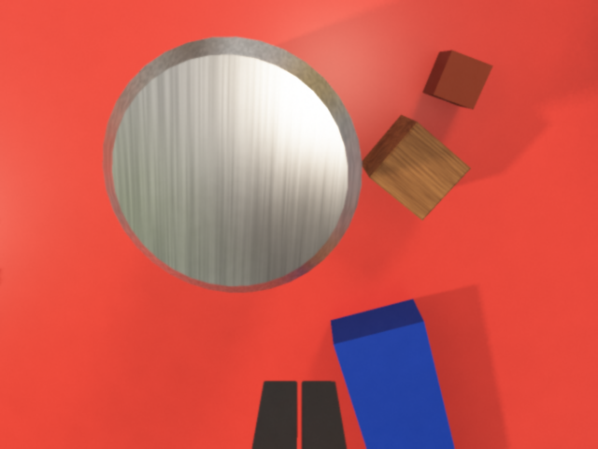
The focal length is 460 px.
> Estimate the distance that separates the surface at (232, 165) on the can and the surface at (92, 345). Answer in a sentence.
I'd say 20.9 cm.
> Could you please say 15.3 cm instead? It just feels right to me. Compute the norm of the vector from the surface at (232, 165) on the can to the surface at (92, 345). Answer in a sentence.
The distance is about 20.9 cm.
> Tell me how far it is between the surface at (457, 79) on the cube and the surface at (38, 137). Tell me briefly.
Just about 20.5 cm.
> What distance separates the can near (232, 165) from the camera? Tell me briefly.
Somewhere near 11.2 cm.
